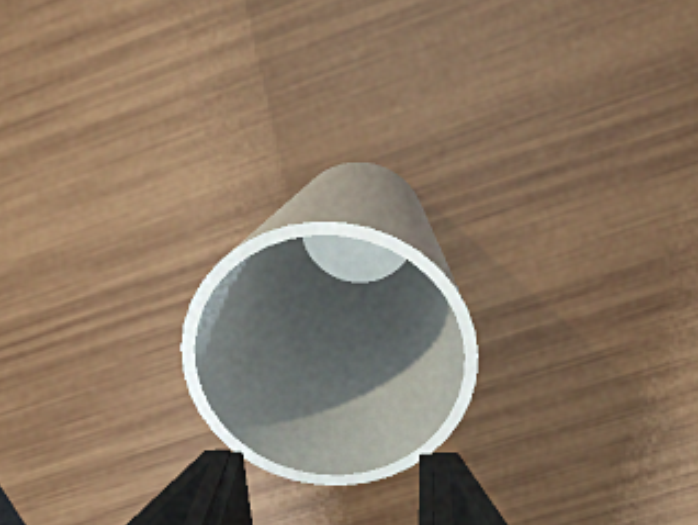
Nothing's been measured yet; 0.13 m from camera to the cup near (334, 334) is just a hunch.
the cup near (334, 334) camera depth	0.231 m.
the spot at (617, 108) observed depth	0.236 m.
